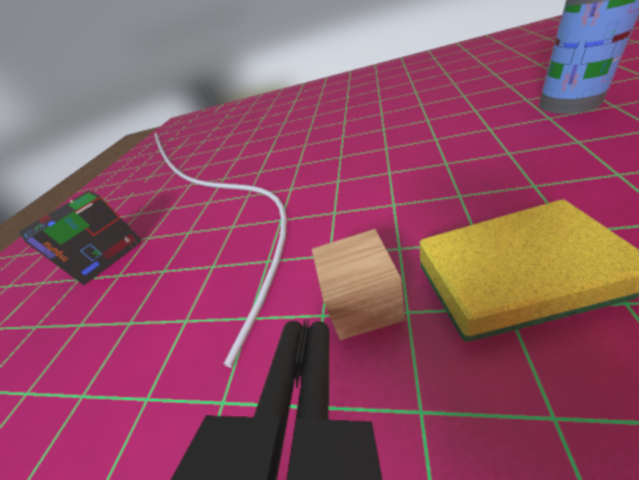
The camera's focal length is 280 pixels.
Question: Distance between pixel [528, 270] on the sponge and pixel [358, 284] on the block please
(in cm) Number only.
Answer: 8.8

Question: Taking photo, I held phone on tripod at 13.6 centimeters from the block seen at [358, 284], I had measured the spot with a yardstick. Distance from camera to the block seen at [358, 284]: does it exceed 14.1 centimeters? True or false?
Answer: False.

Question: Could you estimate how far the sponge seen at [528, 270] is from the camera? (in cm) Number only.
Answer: 13.4

